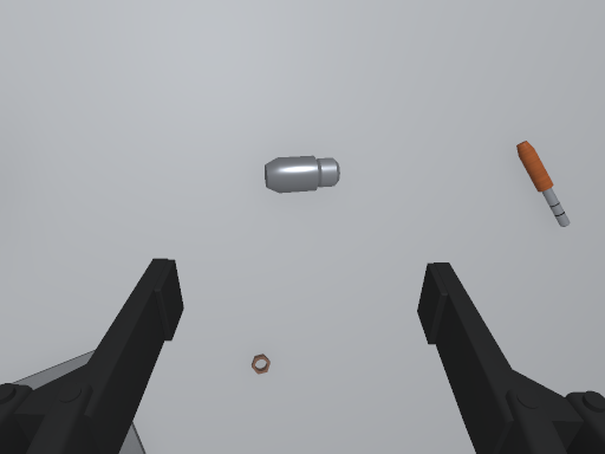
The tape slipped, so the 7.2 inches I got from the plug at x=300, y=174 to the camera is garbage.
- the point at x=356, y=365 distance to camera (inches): 9.9
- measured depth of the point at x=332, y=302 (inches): 9.8
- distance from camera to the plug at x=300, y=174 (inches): 8.8
